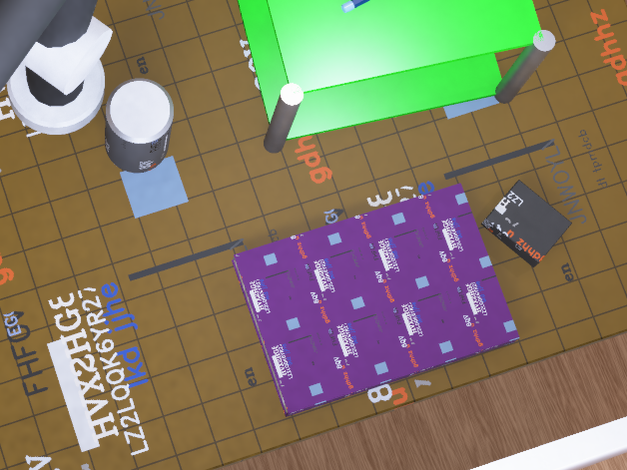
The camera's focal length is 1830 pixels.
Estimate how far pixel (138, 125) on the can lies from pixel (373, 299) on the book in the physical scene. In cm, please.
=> 30 centimetres
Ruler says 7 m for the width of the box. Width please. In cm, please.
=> It looks closer to 7 centimetres, so I'd double-check that 7 m.
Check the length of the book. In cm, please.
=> 25 centimetres
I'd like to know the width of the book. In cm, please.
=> 17 centimetres
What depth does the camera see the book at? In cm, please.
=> 183 centimetres
